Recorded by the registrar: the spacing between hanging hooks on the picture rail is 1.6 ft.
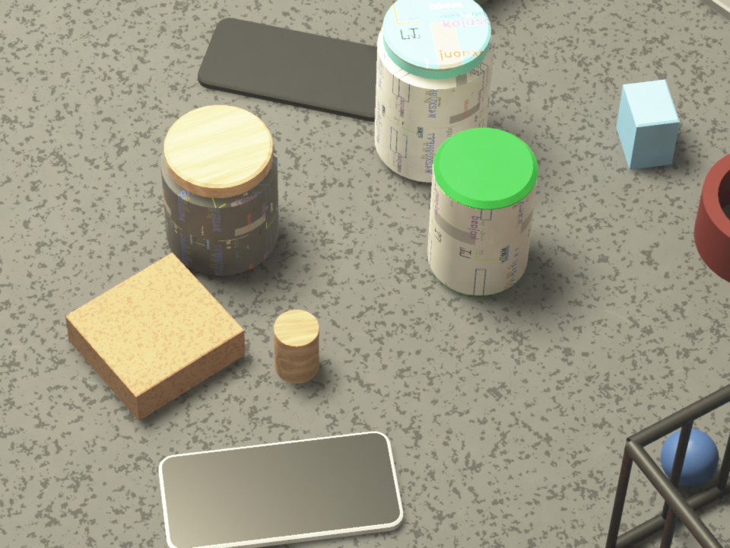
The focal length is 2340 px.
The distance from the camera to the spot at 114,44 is 6.1 ft.
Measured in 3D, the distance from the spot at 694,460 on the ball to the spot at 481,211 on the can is 0.7 ft.
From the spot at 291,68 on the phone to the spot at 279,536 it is 1.4 ft.
